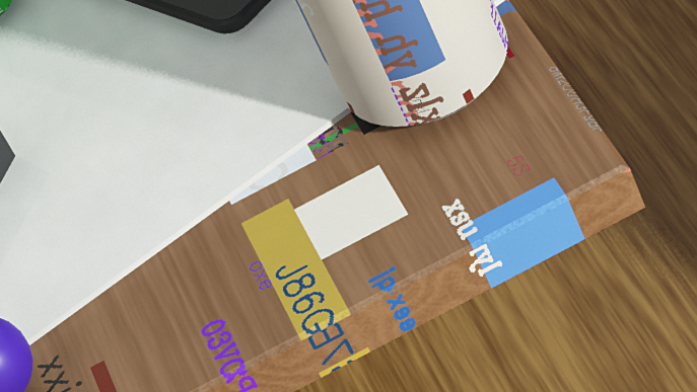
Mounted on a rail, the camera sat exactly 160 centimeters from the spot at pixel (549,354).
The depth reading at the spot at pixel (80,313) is 90 centimeters.
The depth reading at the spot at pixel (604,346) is 159 centimeters.
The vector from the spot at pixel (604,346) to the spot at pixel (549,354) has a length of 3 centimeters.
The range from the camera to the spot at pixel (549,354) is 160 centimeters.
